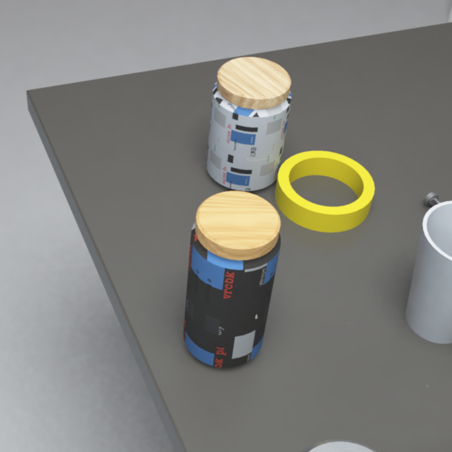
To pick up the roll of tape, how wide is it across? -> 9.5 cm.
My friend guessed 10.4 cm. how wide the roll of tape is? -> 9.5 cm.
